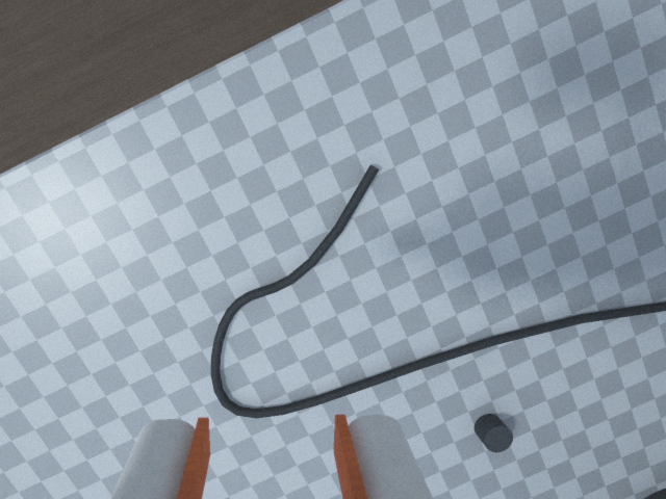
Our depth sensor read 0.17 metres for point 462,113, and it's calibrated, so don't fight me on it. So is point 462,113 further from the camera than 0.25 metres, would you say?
no
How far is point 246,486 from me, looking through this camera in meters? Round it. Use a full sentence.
The camera sees point 246,486 at a depth of 0.19 metres.
